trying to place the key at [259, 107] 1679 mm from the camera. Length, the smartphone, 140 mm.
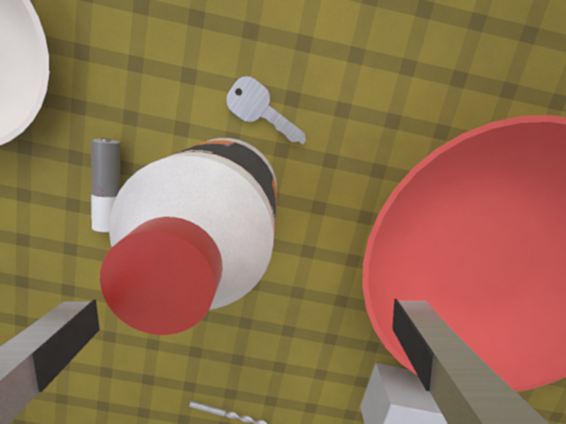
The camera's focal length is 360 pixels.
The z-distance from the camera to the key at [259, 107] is 195 mm.
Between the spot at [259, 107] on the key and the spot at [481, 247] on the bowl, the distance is 153 mm.
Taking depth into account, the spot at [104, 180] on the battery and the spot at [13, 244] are 80 mm apart.
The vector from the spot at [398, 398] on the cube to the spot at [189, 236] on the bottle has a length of 182 mm.
